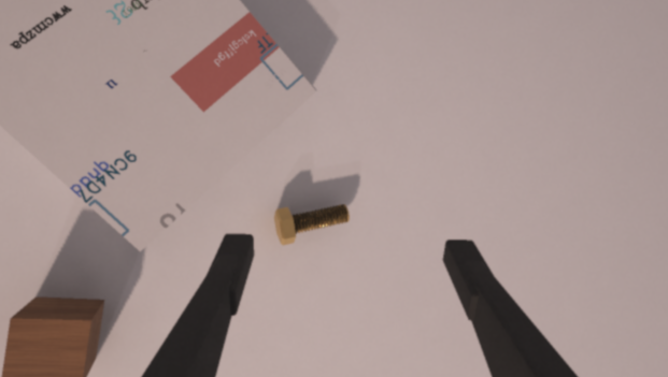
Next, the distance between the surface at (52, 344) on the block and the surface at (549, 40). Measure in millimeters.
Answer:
Approx. 357 mm
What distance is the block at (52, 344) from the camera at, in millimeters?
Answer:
Approx. 193 mm
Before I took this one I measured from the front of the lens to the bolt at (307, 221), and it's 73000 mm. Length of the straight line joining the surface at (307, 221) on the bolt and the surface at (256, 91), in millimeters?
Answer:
Approx. 78 mm
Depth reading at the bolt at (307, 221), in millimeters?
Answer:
Roughly 245 mm. The 73000 mm figure must have the wrong number or unit.
